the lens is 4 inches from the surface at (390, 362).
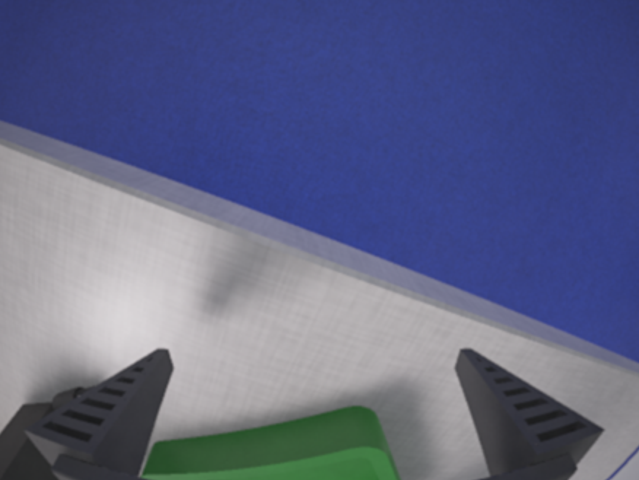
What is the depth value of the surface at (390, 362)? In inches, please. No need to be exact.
4
